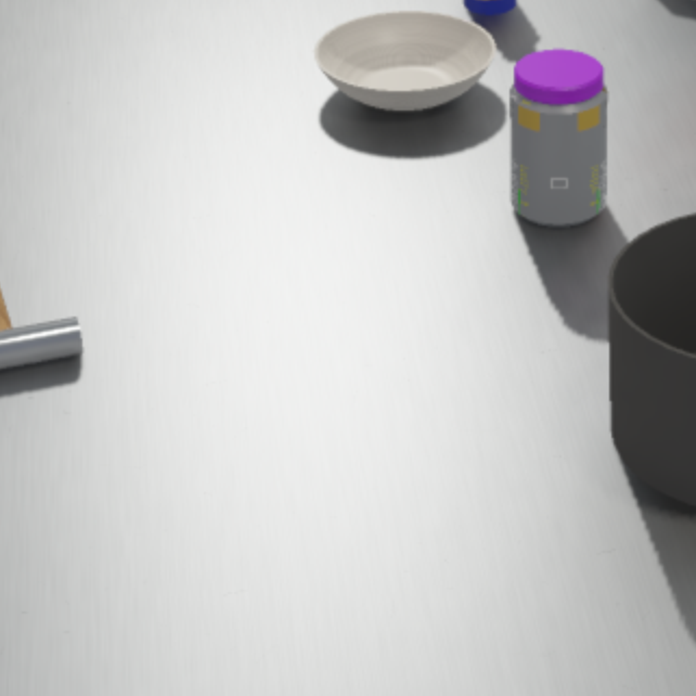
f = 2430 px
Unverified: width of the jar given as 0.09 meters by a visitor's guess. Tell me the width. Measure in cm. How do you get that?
Distance from the camera ~ 184.6 cm
Endpoints: (510, 138), (606, 138)
Size in pixels = 606 - 510 = 96 px
Physical size = distance from the camera * size in pixels / focal length = 184.6 * 96 / 2430 = 7.3 cm
